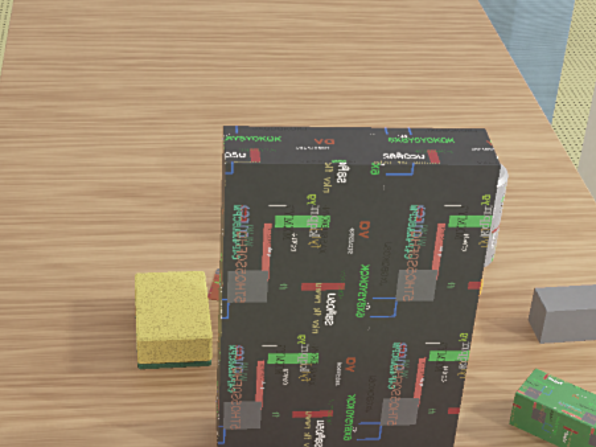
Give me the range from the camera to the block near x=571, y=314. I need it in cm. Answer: approximately 121 centimeters
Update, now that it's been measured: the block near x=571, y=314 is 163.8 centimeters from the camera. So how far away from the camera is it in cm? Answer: 163.8 centimeters
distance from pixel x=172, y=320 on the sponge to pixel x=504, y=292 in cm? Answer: approximately 48.4 centimeters
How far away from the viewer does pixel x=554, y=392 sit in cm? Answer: approximately 149.8 centimeters
